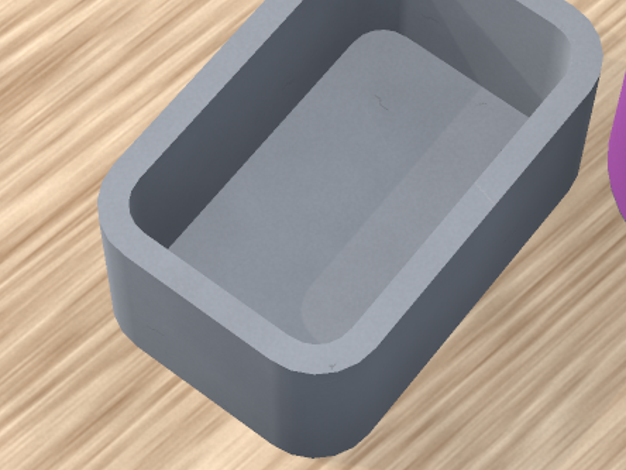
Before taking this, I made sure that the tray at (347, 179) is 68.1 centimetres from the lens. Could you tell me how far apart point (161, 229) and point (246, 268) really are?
2.8 centimetres
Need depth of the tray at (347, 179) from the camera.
The depth is 68.1 centimetres.
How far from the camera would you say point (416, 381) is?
Depth: 65.7 centimetres.
